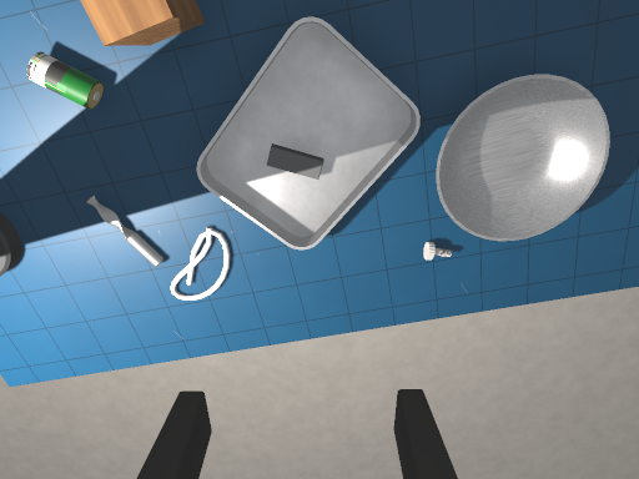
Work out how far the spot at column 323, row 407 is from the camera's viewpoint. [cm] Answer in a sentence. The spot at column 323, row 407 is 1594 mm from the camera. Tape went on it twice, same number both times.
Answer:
It's 159.4cm away.
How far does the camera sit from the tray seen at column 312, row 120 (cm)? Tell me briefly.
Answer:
37.1cm.
